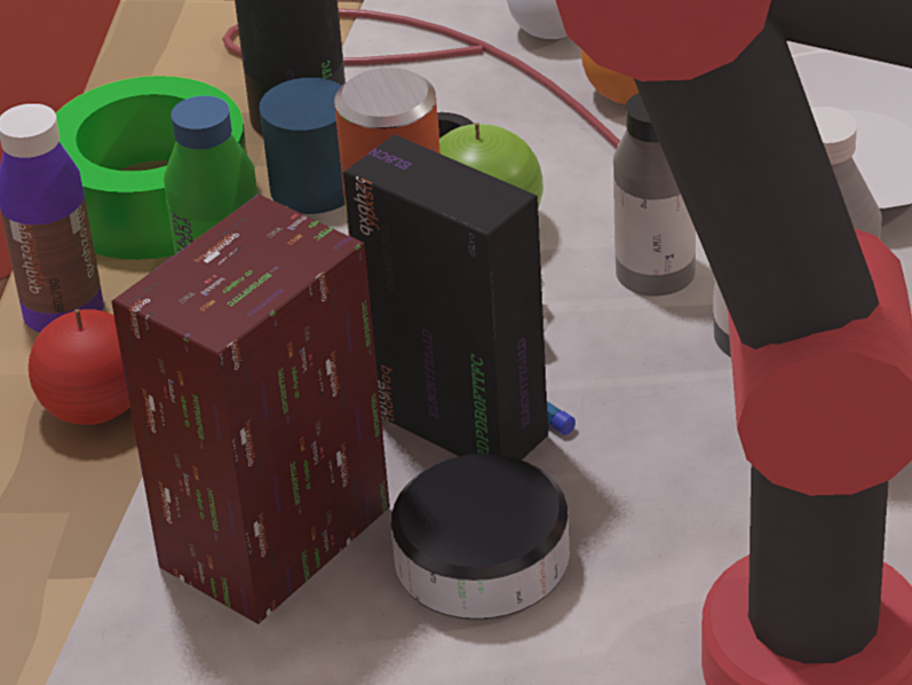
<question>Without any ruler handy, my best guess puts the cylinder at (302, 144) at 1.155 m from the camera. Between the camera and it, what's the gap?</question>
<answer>~1.416 m.</answer>
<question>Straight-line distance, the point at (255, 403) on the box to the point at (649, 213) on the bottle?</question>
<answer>~0.298 m.</answer>
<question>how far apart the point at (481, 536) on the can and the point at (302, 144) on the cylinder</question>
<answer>~0.32 m.</answer>
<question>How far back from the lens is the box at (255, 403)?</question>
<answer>~1.123 m.</answer>
